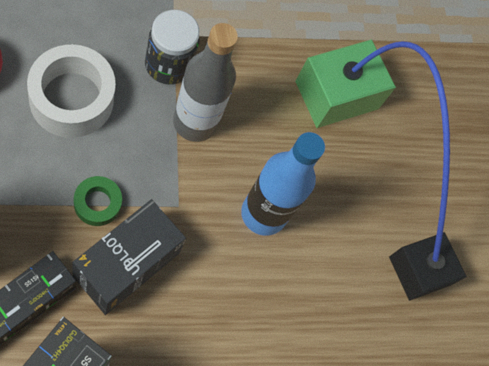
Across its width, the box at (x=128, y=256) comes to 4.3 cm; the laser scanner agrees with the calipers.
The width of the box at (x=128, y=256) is 4.3 cm.
